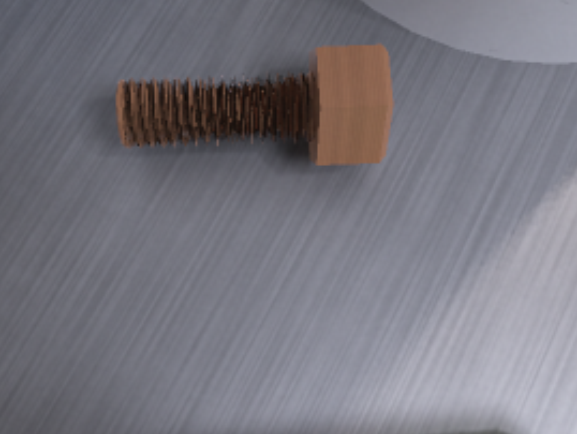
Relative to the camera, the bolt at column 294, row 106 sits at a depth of 3.6 inches.
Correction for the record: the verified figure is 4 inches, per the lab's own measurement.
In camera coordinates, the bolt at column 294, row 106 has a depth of 4 inches.
